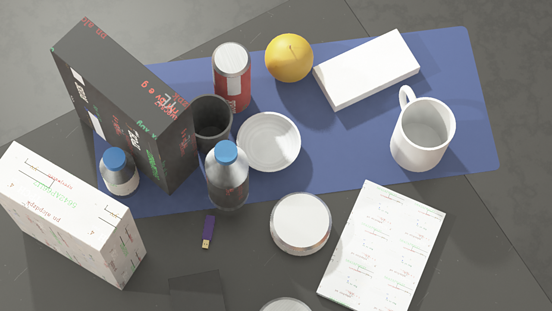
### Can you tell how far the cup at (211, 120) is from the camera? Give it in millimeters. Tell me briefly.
It's about 1396 millimeters away.

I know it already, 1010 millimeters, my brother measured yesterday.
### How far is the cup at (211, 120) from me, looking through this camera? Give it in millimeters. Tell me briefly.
Depth: 1010 millimeters.

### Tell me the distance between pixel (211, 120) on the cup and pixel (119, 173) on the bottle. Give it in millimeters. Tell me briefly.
Straight line: 123 millimeters.

